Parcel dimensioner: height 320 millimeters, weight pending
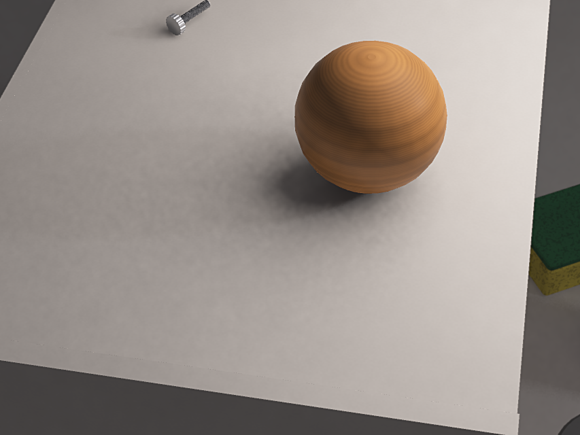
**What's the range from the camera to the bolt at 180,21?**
394 millimeters

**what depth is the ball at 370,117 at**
314 millimeters

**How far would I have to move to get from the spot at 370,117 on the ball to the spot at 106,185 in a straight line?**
85 millimeters

